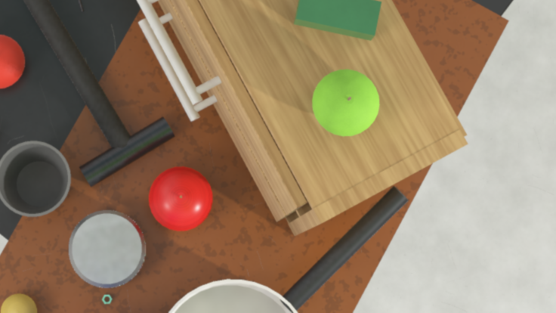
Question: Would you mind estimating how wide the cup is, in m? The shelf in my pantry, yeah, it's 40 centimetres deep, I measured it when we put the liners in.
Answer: 0.08 meters

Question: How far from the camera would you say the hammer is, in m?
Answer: 1.94 meters

